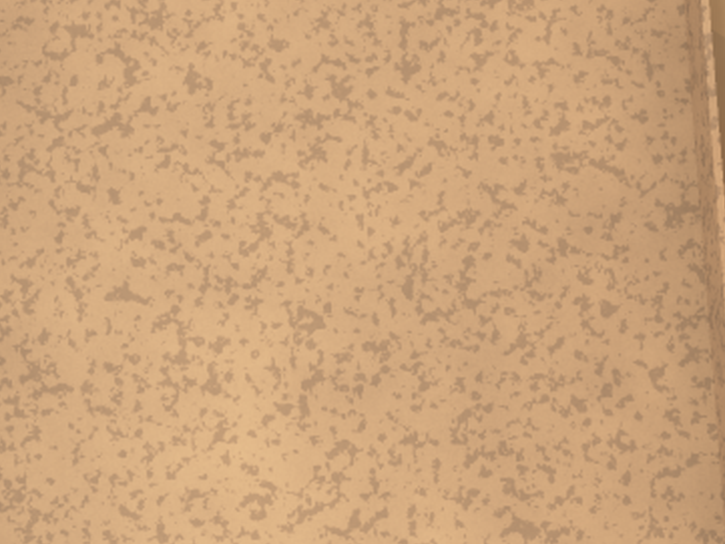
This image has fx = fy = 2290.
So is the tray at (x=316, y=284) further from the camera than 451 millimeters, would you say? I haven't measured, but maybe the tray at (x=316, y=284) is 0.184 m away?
Yes
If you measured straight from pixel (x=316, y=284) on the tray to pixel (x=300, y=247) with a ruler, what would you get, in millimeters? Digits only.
11
